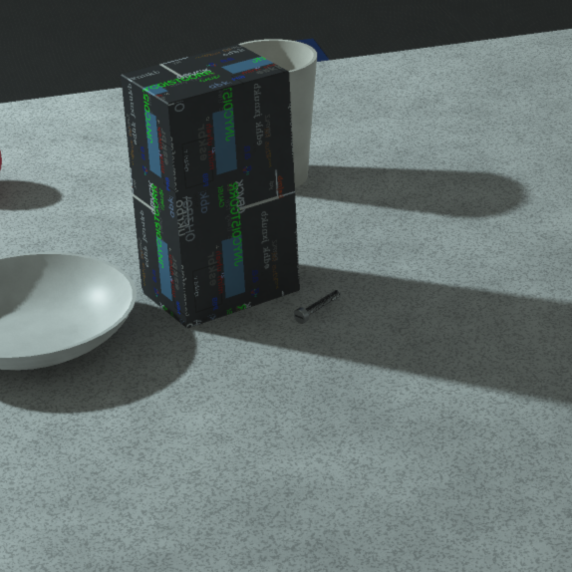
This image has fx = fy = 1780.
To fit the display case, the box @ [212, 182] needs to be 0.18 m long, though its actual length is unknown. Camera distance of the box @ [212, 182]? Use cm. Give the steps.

Real span ≈ 19.1 cm
Edges: (202, 53), (228, 314)
Span in the image = √((228 - 202)² + (314 - 53)²) = 262 px
Depth = focal length · real span / span in the image = 1780 · 19.1 / 262 = 129.8 cm
